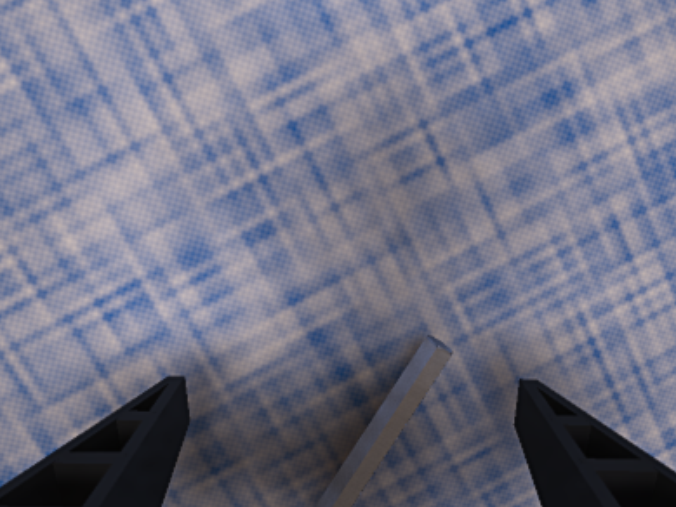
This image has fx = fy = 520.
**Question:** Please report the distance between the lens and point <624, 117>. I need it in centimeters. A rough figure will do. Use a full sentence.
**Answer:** In camera coordinates, point <624, 117> has a depth of 15 cm.

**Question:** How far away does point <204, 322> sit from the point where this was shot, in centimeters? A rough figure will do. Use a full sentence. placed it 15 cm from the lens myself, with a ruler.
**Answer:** Point <204, 322> is at a depth of 15 cm.

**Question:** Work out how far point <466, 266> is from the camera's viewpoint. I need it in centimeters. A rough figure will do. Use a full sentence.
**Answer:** The range from the camera to point <466, 266> is 15 cm.

